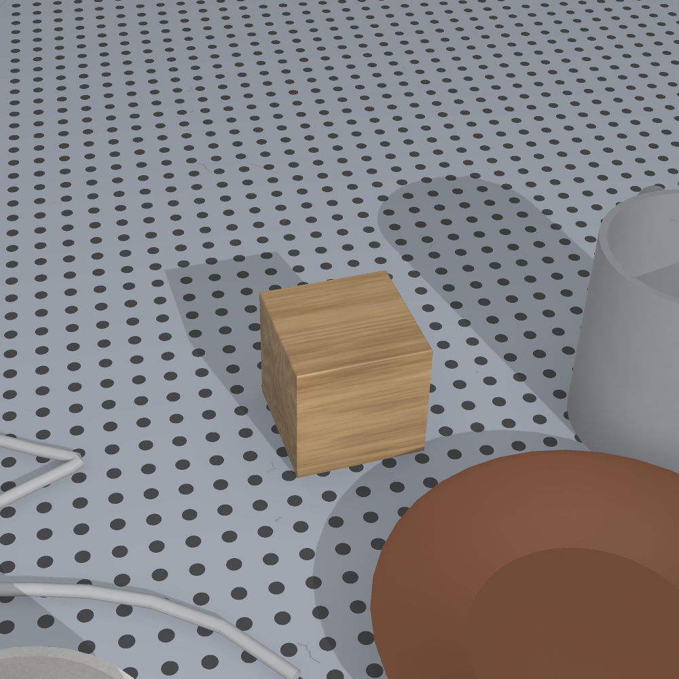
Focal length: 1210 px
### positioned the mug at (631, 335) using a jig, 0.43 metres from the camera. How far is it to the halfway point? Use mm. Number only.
215

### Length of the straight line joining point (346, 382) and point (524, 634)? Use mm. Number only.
107

